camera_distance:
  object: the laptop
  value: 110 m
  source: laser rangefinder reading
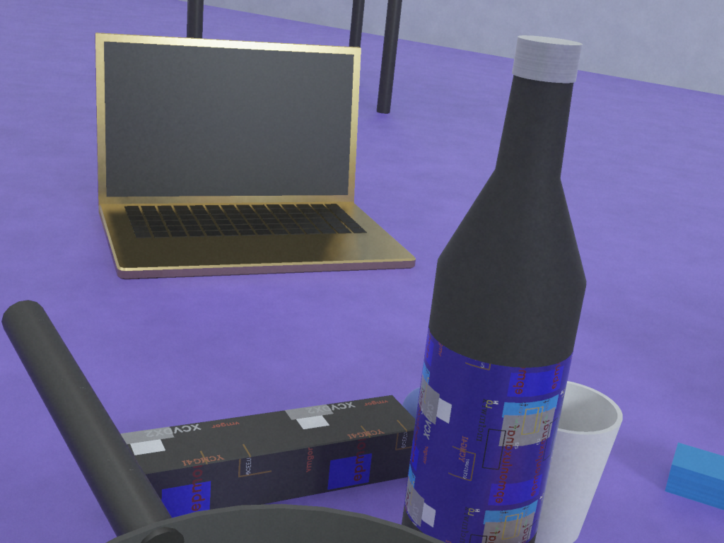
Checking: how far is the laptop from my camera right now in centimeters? It looks closer to 109.6cm, so I'd double-check that 110 m.
